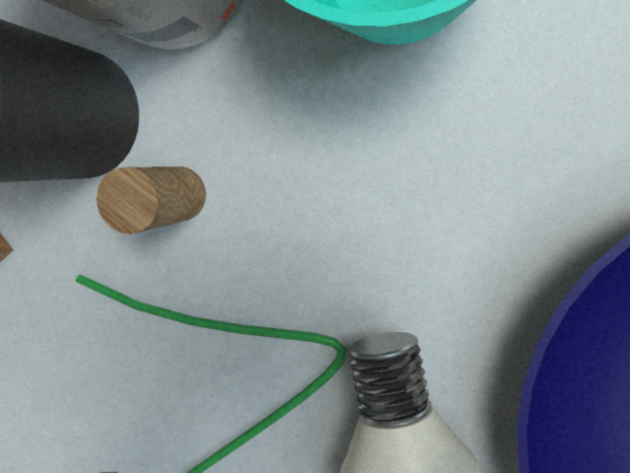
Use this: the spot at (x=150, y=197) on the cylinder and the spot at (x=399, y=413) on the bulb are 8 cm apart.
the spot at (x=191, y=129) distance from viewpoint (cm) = 16.5
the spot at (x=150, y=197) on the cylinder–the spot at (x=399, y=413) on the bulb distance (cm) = 8
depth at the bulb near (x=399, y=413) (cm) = 13.6
